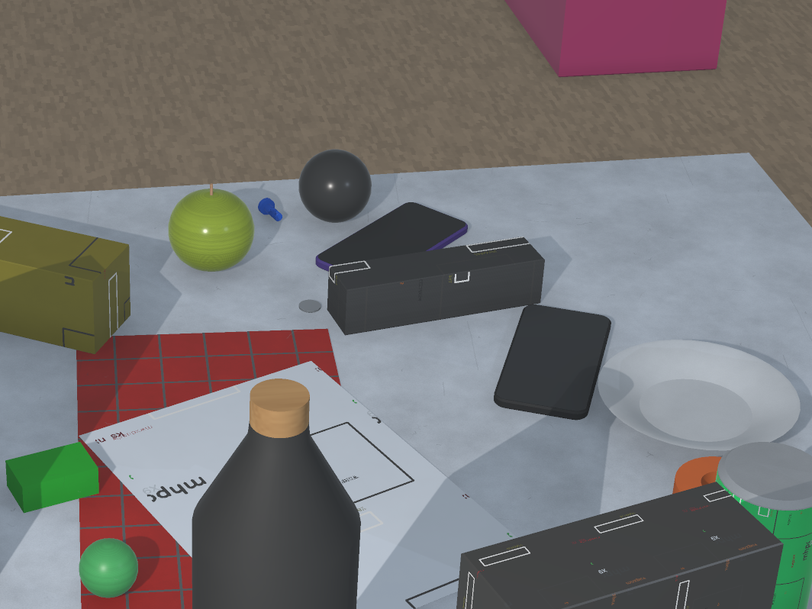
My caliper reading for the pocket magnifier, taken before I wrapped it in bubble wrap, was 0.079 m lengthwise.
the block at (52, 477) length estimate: 0.06 m
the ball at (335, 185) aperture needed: 0.07 m
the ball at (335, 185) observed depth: 1.74 m
